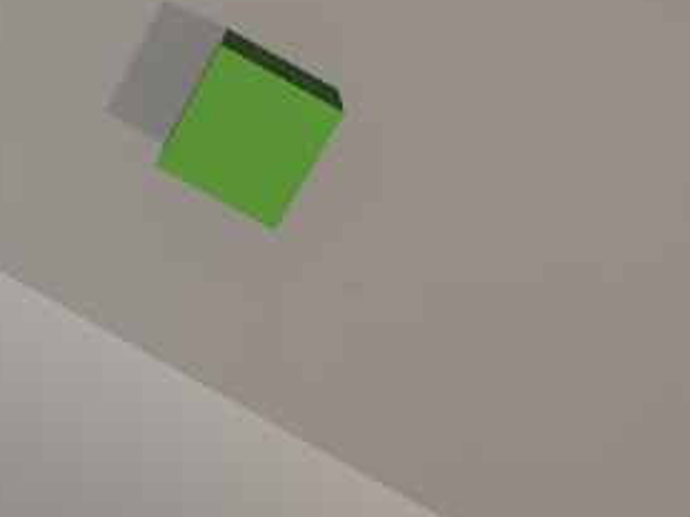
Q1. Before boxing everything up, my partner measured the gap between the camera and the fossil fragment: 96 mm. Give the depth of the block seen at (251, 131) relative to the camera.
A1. 259 mm

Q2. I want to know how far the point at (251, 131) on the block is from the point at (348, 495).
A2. 116 mm

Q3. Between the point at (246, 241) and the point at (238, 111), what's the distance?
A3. 50 mm

